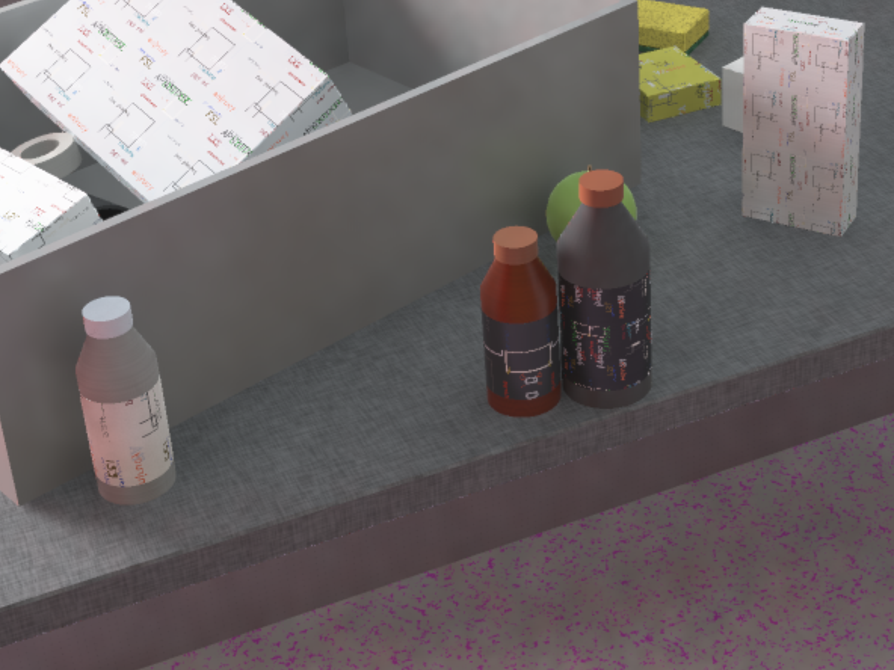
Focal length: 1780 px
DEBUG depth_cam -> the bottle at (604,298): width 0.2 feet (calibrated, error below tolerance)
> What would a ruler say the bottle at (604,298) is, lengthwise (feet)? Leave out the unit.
0.6
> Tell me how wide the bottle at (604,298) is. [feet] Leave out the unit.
0.2
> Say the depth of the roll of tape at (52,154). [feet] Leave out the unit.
4.5
